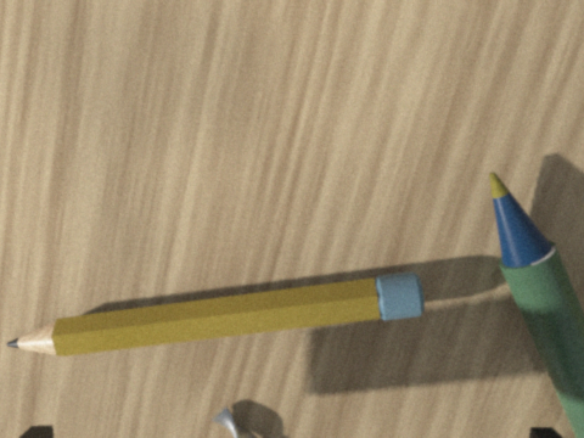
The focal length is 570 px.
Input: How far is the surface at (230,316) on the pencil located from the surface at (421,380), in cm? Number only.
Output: 4.8
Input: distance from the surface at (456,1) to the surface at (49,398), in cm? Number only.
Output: 13
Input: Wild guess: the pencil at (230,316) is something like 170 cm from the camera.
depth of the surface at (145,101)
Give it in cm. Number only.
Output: 12
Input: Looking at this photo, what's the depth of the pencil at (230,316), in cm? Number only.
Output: 12.2
